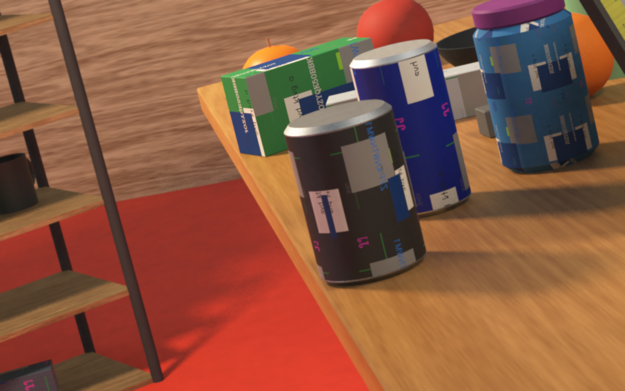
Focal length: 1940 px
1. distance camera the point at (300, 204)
~5.2 feet
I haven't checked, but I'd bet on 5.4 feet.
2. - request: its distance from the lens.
~5.2 feet
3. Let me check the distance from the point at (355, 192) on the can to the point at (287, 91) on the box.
~1.8 feet
